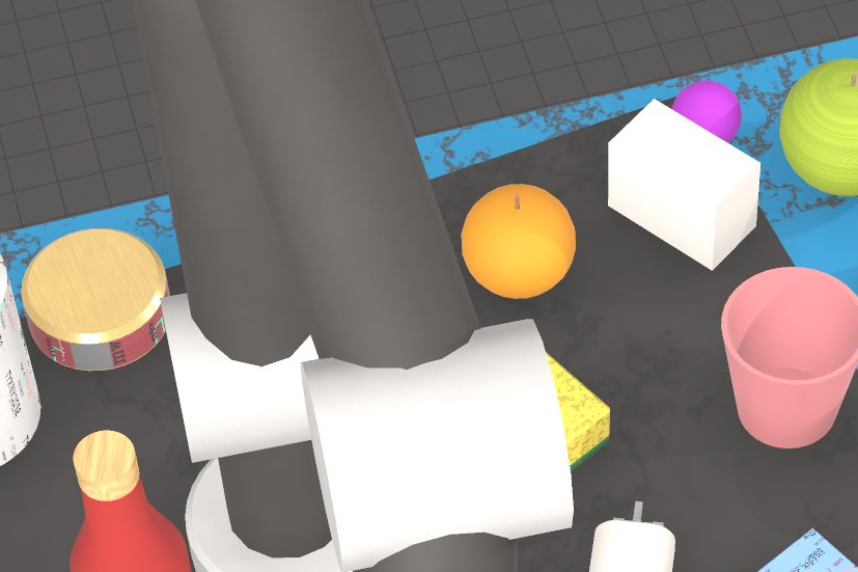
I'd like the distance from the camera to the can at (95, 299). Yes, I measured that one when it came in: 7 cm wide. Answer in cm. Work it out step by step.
True size ≈ 7.0 cm (your figure)
Edges: (26, 317), (166, 282)
Size in pixels = sqrt((166 - 26)^2 + (317 - 282)^2) = 144 px
Focal length ≈ 3040 px
Distance = focal length * true size / size in pixels = 3040 * 7.0 / 144 = 147.8 cm
